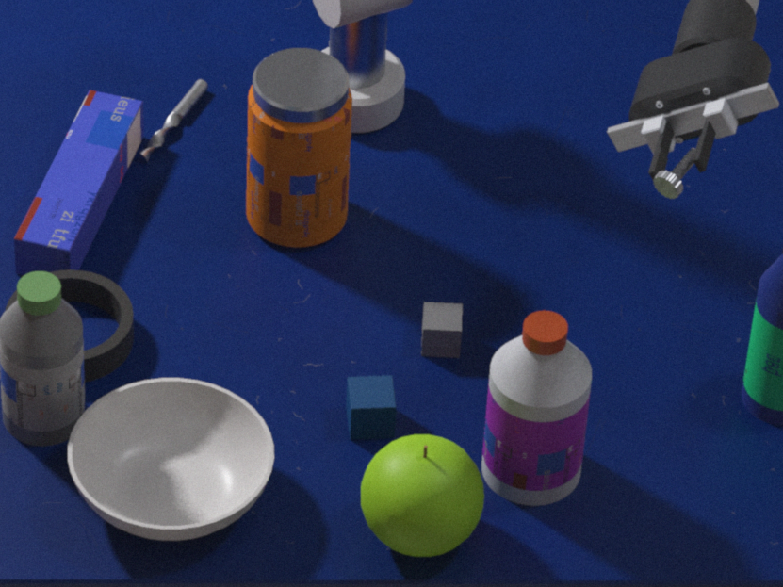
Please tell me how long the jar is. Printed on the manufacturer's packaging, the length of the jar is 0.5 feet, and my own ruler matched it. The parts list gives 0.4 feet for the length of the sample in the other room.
0.5 feet

